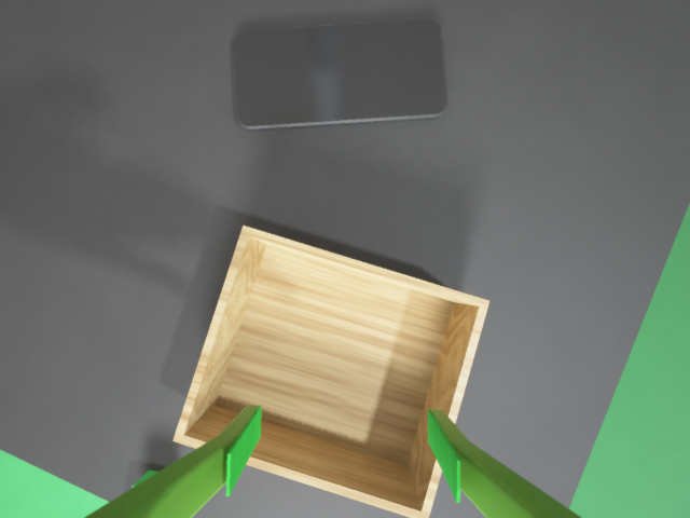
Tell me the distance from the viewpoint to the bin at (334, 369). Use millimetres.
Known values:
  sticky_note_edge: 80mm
275mm
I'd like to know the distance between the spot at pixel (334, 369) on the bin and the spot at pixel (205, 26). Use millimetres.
283mm
